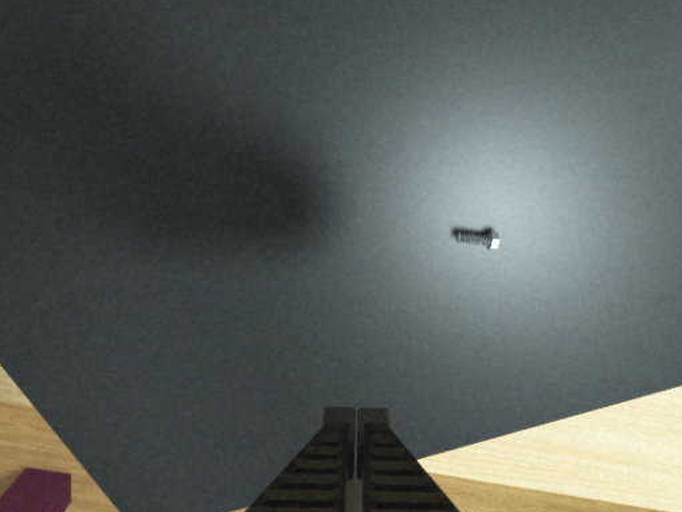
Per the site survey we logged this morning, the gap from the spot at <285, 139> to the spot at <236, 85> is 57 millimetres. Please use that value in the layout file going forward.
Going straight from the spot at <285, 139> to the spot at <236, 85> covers 57 millimetres.
